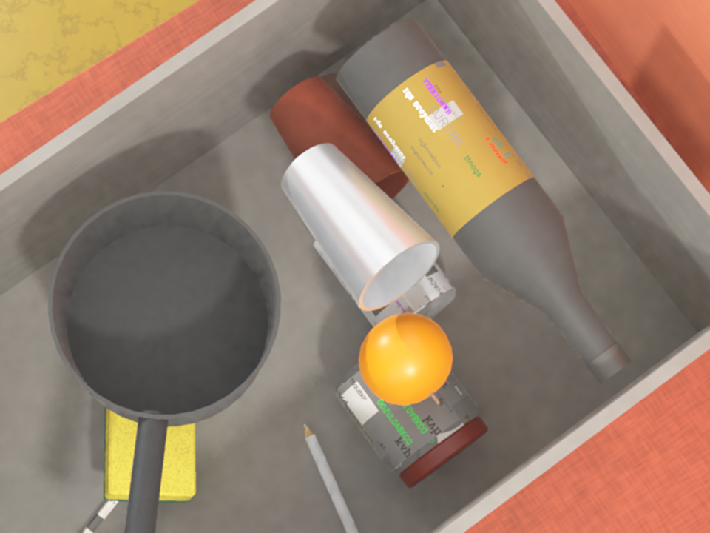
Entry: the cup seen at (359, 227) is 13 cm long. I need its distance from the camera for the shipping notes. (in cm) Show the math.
Actual span = 13.0 cm (given)
Endpoints: (289, 166), (411, 287)
Span in the image = √((411 - 289)² + (287 - 166)²) = 172 px
Focal length ≈ 1420 px
Distance = focal length × actual span / span in the image = 1420 × 13.0 / 172 = 107.3 cm
